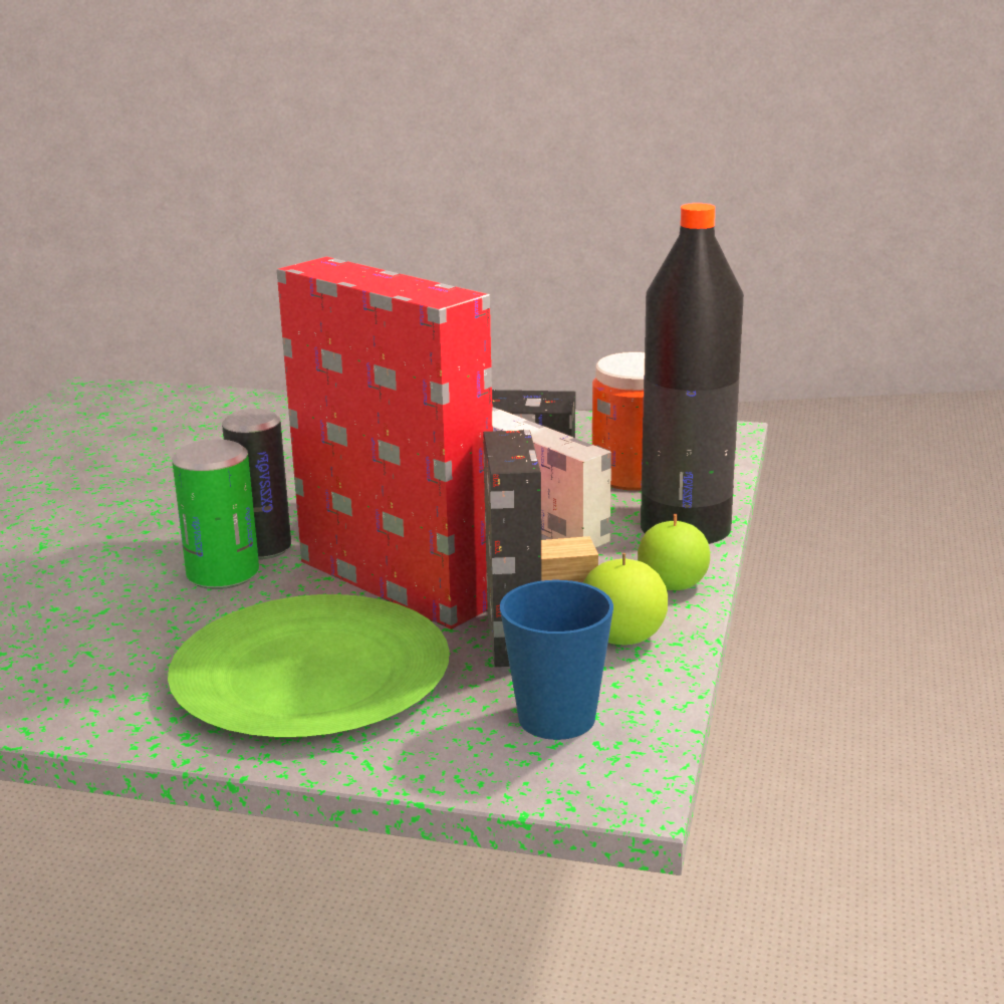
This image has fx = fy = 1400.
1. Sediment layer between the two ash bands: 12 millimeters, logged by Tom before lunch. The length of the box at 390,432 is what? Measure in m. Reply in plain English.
It comes to about 0.286m.
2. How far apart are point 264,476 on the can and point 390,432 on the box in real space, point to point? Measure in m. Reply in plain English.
Roughly 0.177m.
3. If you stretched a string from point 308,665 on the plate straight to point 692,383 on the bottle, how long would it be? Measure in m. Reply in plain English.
Around 0.425m, point to point.
